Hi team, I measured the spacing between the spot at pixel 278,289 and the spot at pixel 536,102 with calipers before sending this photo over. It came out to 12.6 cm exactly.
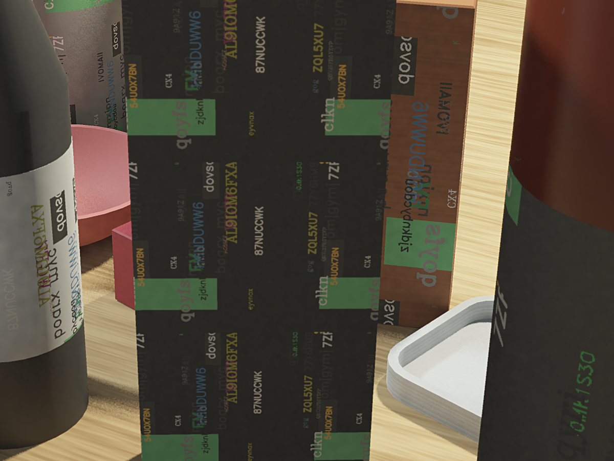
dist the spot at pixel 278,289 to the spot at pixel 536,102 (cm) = 12.6
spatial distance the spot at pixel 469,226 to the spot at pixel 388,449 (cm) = 25.2
